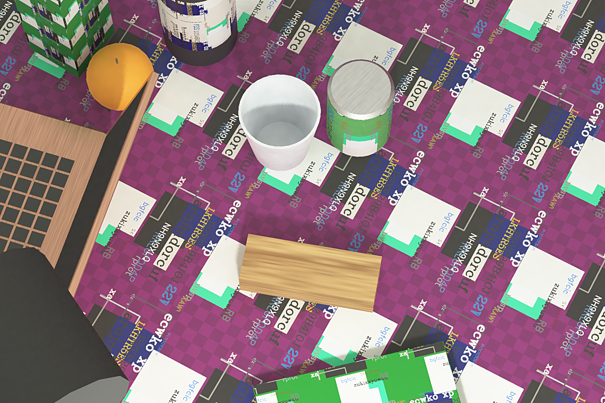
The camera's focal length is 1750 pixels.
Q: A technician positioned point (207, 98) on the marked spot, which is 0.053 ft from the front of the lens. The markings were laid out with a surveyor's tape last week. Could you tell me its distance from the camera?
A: Roughly 6.7 ft. The 0.053 ft figure must have the wrong number or unit.
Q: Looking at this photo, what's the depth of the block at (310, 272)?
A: 6.3 ft
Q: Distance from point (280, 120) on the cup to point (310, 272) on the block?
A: 0.7 ft
